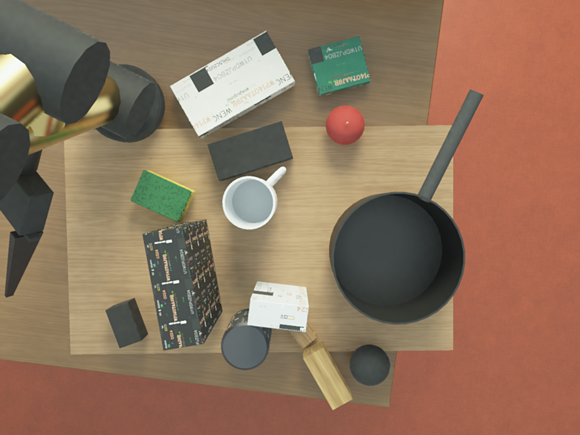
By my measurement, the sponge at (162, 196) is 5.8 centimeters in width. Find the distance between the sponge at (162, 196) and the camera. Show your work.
Physical size = 5.8 cm, as given
Edges: (155, 212), (170, 179)
Size in pixels = √((170 - 155)² + (212 - 179)²) = 36 px
Focal length ≈ 580 px
Distance = focal length × physical size / size in pixels = 580 × 5.8 / 36 = 93.4 cm
